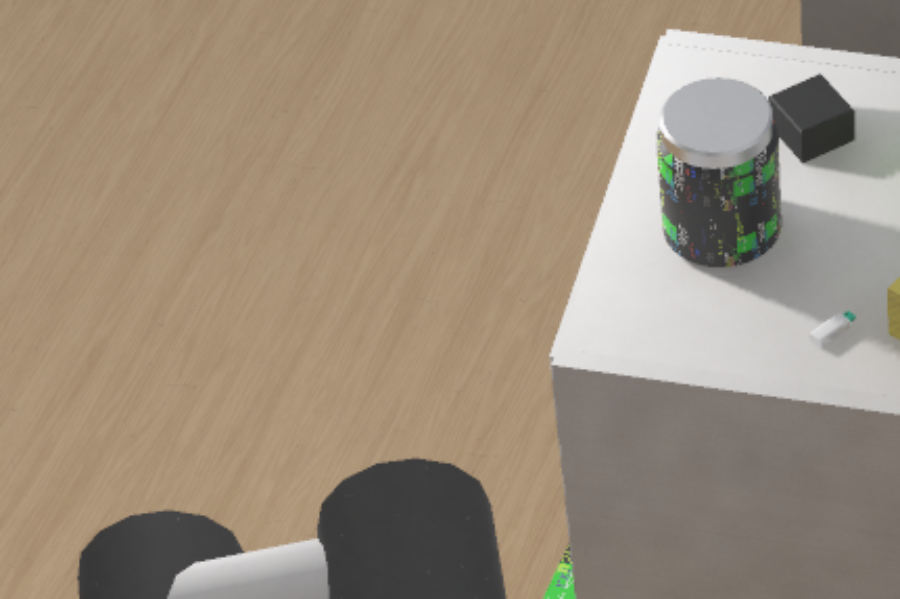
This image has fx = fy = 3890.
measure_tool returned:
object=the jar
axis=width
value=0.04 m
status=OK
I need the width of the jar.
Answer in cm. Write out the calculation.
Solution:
Actual size = 4.0 cm (given)
No estimate is needed, so the answer is 4.0 cm.
